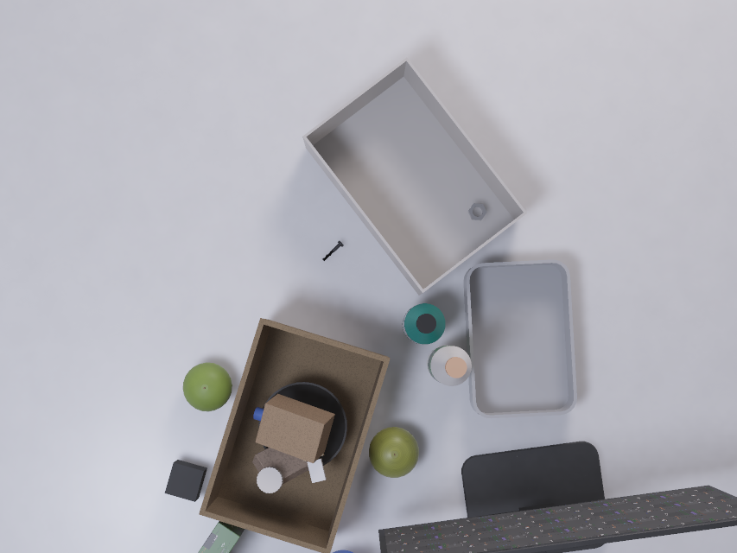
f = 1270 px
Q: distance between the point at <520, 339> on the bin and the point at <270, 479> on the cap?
~0.46 m
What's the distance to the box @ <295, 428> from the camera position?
~1.86 m
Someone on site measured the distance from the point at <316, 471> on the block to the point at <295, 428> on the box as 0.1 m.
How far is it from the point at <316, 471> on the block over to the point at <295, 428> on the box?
0.1 m
